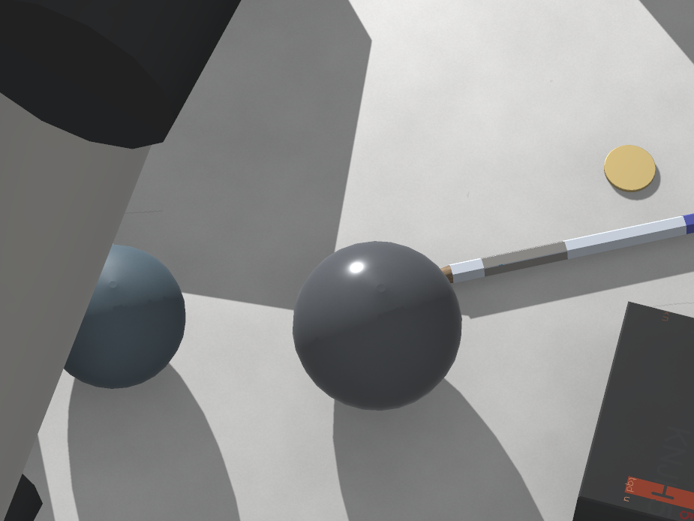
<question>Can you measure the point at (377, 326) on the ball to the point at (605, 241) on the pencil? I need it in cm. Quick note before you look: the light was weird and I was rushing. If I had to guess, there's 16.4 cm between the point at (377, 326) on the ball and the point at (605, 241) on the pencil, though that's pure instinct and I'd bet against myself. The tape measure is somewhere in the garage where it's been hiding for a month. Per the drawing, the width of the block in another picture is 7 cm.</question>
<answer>12.9 cm</answer>
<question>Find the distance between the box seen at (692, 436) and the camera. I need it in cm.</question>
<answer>162 cm</answer>
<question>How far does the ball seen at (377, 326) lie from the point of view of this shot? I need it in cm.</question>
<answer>159.7 cm</answer>
